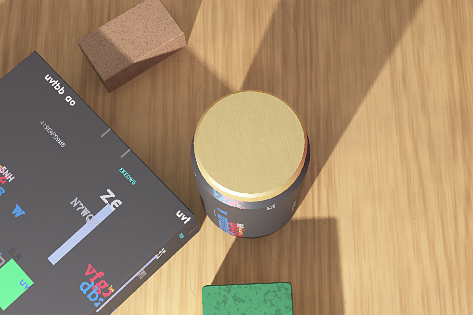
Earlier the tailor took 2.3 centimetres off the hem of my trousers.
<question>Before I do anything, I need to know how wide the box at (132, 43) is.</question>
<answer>5 centimetres</answer>
